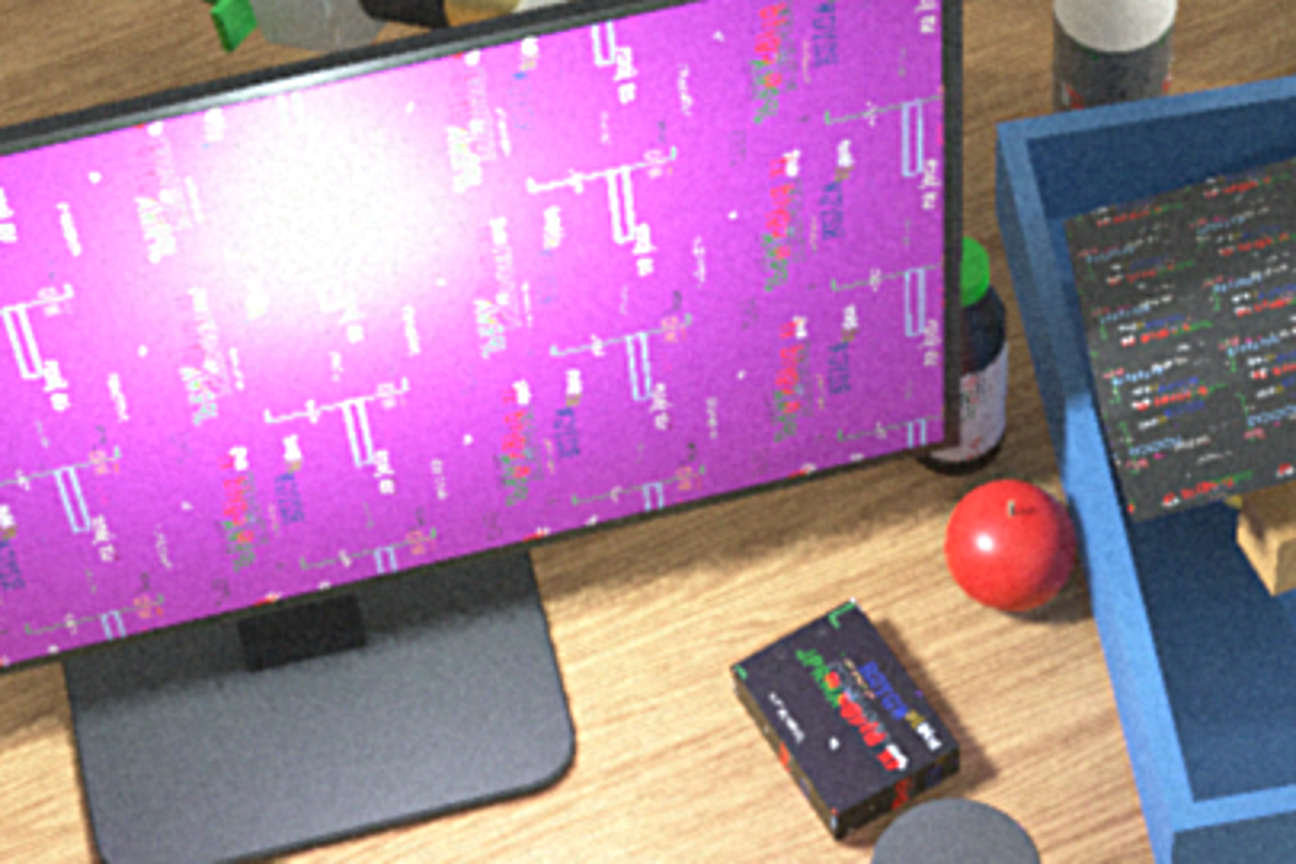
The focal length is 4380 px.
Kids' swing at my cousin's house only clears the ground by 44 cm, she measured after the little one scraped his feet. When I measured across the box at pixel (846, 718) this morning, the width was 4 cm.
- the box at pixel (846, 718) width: 4 cm.
